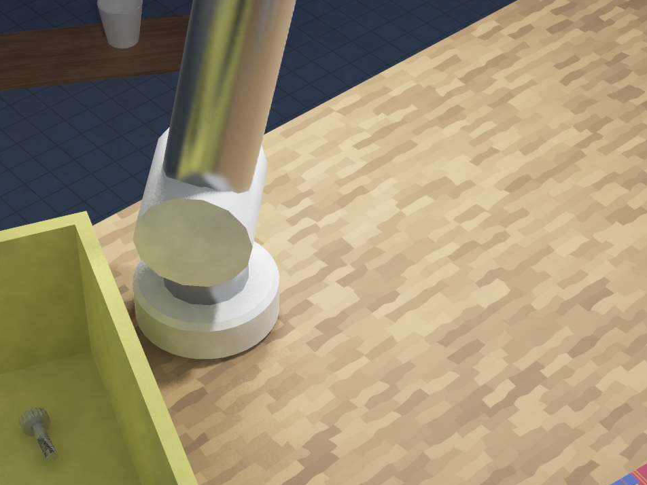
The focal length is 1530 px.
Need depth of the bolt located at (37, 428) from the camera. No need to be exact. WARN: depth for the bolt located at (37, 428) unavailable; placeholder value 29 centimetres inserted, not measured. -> 98 centimetres
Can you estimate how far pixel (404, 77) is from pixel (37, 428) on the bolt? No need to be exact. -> 48 centimetres
